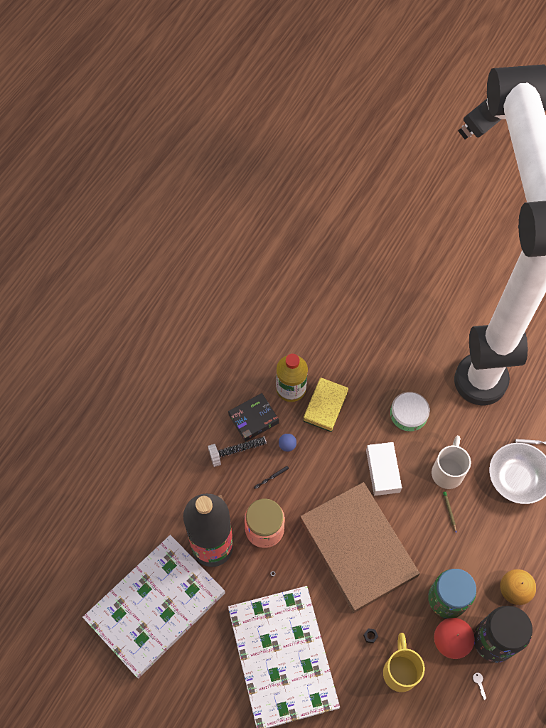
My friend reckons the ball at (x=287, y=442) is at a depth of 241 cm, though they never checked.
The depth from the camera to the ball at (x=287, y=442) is 212 cm.
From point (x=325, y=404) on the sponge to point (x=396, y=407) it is 16 cm.
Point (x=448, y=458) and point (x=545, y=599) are 35 cm apart.
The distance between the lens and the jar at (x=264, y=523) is 198 cm.
